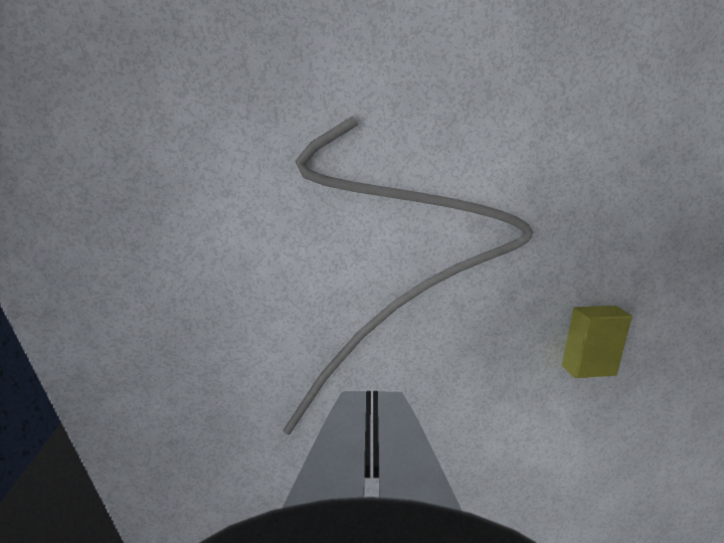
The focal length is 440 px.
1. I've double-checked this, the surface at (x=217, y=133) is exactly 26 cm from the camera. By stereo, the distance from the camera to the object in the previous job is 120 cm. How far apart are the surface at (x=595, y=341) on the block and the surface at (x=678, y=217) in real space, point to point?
10.9 cm
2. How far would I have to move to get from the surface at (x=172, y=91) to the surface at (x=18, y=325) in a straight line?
18.2 cm
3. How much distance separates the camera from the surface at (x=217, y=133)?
26 cm
